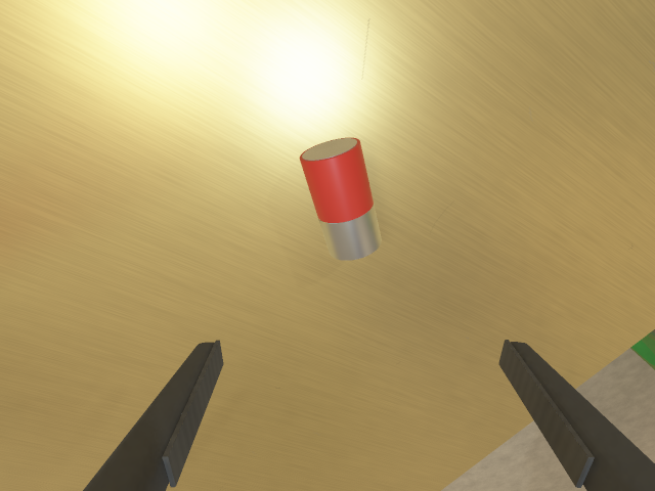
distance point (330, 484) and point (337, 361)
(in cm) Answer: about 19.3cm
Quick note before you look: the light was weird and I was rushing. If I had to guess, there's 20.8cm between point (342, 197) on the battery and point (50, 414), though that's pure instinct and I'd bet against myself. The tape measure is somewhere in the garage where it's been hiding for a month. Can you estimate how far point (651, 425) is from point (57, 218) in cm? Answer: about 267.9cm
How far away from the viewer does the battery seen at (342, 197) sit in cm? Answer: about 17.9cm
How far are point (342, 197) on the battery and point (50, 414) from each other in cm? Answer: about 31.2cm
